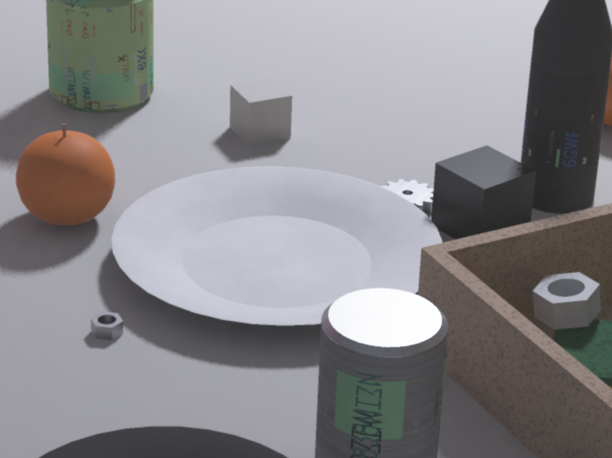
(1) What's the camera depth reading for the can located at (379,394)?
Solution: Estimated at 42.3 inches.
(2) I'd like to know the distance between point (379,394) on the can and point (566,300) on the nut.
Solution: approx 8.3 inches
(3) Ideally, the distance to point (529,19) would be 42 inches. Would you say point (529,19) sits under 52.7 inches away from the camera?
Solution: no
